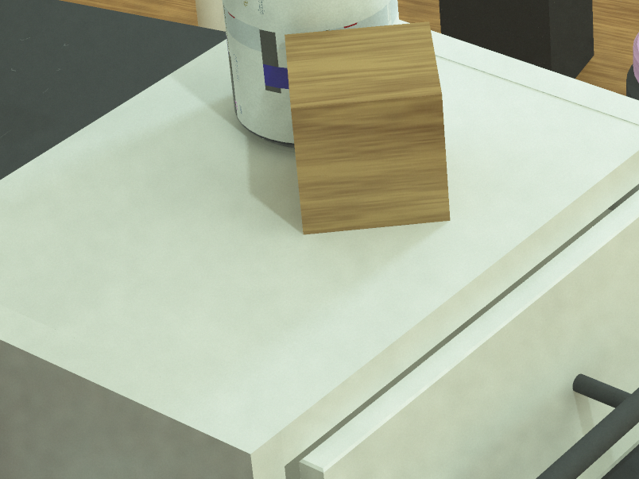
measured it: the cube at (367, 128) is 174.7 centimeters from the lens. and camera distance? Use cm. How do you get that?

Depth ≈ 174.7 cm (as stated)
There's nothing to calculate: the depth is 174.7 cm.
